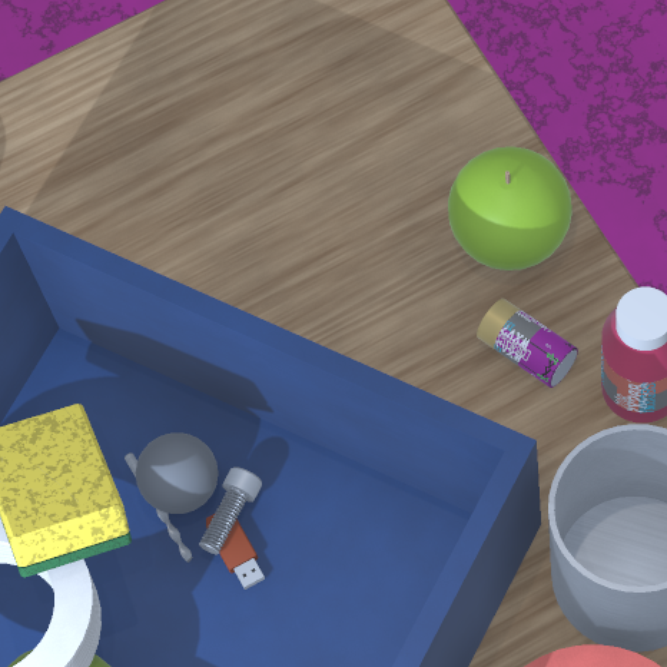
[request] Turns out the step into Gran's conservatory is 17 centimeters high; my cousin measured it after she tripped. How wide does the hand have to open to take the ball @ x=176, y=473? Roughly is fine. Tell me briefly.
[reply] Looks like 4 centimeters.
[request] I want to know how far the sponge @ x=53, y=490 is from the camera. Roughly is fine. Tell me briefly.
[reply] About 119 centimeters.
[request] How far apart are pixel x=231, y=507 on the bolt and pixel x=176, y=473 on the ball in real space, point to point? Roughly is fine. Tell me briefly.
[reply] Approximately 4 centimeters.
